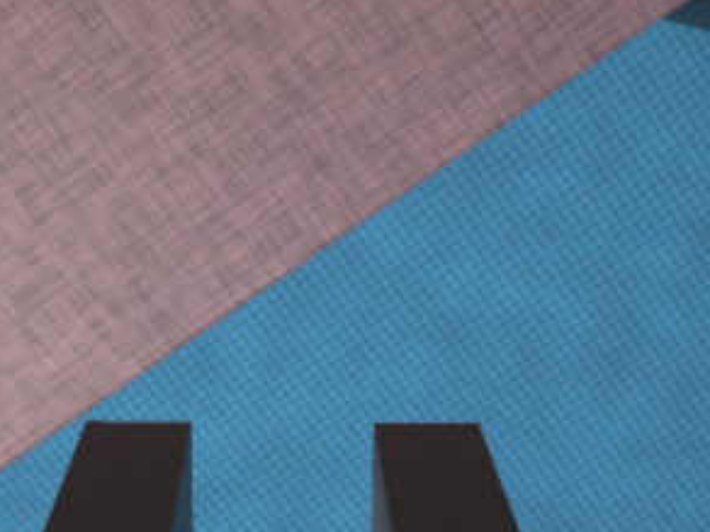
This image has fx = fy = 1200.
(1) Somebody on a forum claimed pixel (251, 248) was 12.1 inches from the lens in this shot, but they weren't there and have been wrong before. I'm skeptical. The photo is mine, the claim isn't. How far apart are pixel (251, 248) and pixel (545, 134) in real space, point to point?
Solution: ~27.1 inches
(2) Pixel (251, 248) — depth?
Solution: Close to 13.9 inches.
